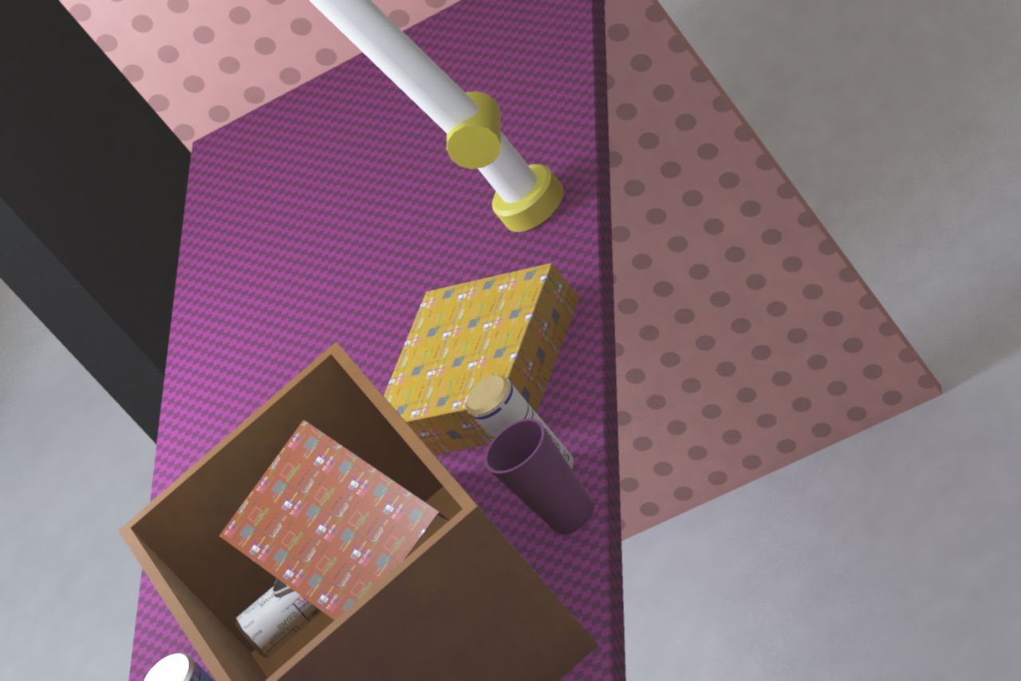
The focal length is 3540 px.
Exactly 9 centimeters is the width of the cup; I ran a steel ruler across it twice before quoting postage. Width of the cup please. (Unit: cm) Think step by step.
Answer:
True span = 9.0 cm (as stated)
No estimate is needed, so the answer is 9.0 cm.
